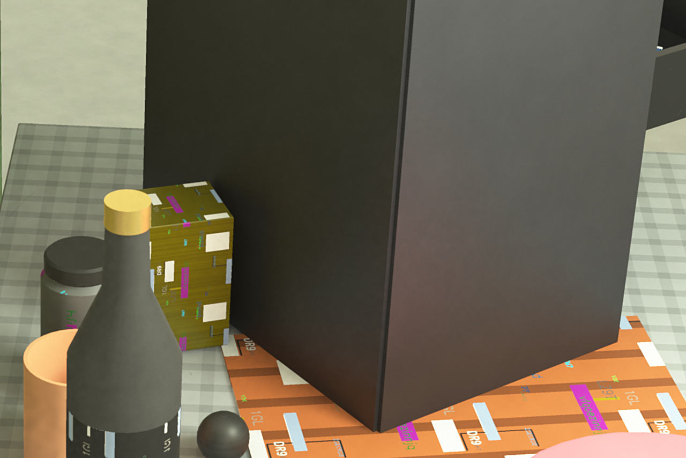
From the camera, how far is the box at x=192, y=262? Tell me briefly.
The camera is 1.9 metres from the box at x=192, y=262.
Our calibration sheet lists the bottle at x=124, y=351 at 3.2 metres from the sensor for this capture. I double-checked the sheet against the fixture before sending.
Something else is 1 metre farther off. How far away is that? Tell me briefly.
Going by the figure you gave, it's 4.2 metres.
